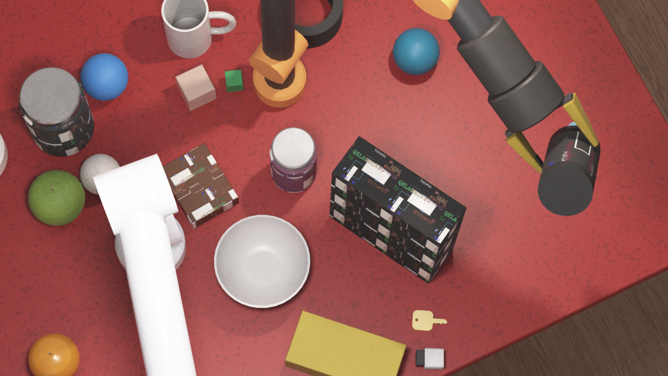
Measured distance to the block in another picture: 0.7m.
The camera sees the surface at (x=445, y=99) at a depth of 2.4m.
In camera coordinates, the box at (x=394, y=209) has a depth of 2.1m.
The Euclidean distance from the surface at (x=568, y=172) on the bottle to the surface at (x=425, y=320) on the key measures 0.4m.
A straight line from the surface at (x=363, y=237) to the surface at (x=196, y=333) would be 0.3m long.
